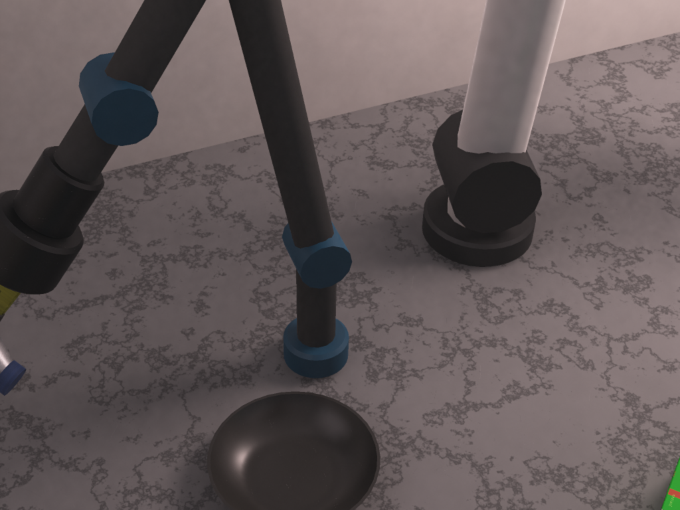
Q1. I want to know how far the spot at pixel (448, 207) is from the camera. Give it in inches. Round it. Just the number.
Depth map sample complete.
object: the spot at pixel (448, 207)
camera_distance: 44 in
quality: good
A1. 44

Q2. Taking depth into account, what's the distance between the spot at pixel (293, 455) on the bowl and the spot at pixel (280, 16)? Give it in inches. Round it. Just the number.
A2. 15

